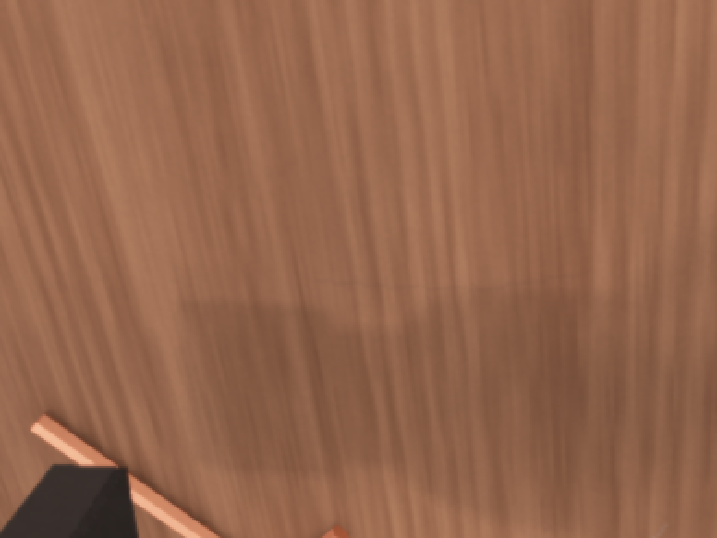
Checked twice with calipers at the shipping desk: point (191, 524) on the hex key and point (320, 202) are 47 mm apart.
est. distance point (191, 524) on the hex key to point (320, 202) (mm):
47
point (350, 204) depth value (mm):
93
